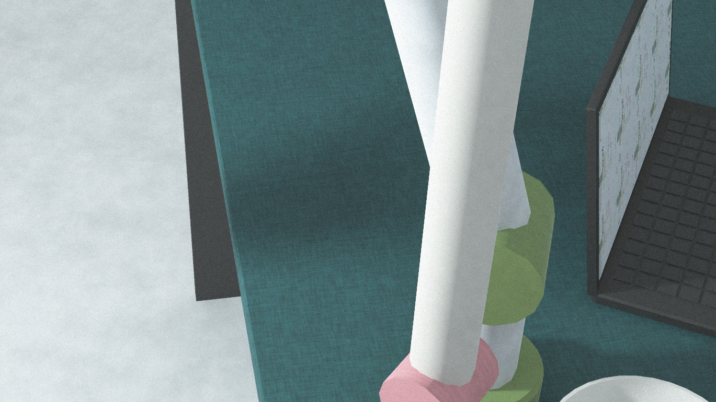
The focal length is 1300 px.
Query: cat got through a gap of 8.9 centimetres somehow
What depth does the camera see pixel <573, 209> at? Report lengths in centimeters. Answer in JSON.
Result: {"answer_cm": 120}
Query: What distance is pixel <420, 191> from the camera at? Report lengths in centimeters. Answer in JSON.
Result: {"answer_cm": 121.2}
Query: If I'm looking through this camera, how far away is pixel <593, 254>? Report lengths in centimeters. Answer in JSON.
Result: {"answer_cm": 107.5}
